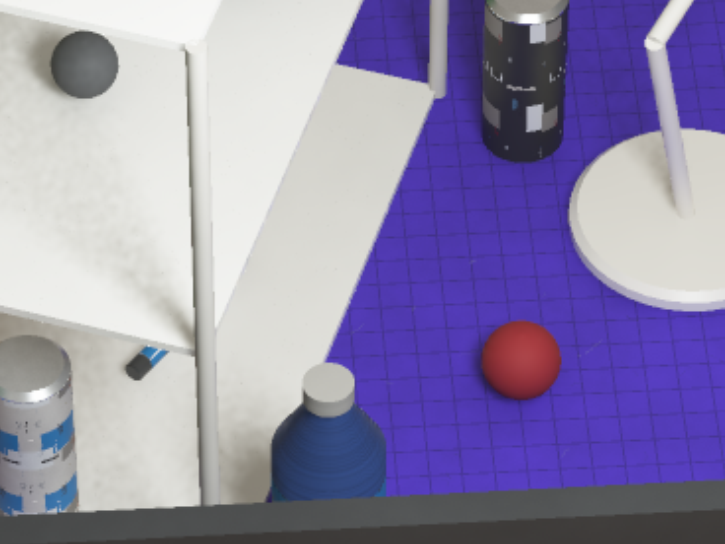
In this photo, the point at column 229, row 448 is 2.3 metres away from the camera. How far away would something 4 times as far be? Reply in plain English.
That comes to 9.2 metres.
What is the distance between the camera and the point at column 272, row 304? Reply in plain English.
2.36 metres.
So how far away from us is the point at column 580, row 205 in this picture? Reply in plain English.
That's 2.39 metres.
